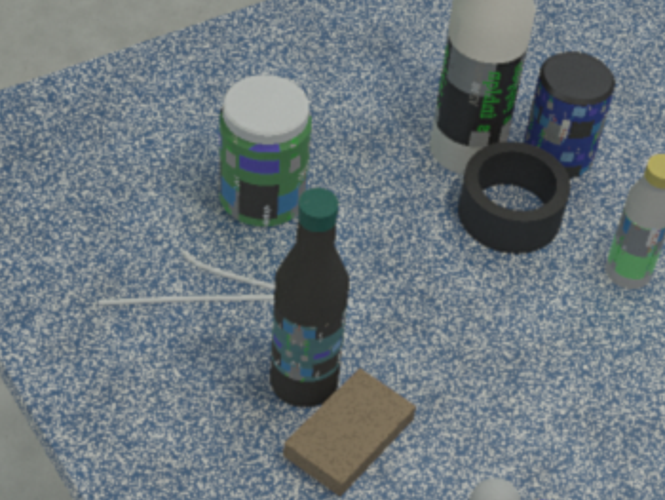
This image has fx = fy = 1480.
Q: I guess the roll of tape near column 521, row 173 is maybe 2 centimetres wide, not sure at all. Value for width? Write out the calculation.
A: Distance from the camera ≈ 138.5 cm
Edge pixels: (463, 188), (566, 207)
Size in pixels = sqrt((566 - 463)^2 + (207 - 188)^2) = 105 px
True size = distance from the camera * size in pixels / focal length = 138.5 * 105 / 1480 = 9.8 cm
